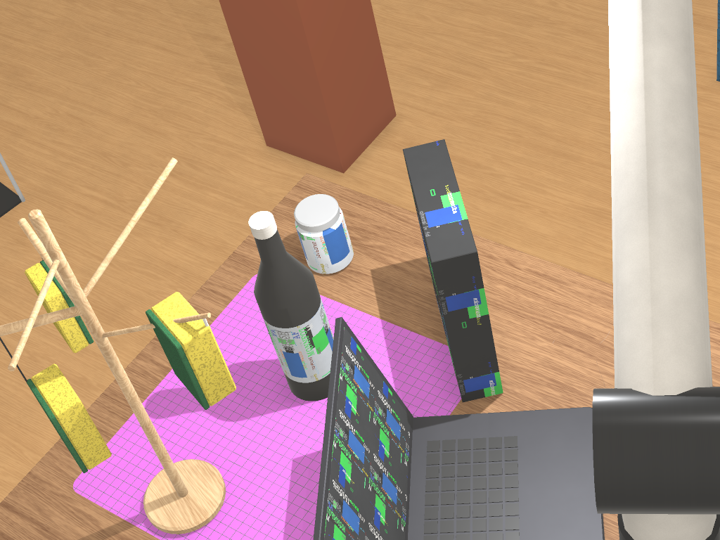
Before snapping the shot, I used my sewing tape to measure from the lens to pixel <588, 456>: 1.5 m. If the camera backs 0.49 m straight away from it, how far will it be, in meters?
It works out to 1.99 m.

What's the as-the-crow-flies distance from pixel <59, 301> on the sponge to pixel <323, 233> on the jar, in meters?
It comes to 0.45 m.

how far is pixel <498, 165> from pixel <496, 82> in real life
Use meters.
Straight line: 0.31 m.

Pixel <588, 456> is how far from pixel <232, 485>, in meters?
It comes to 0.43 m.

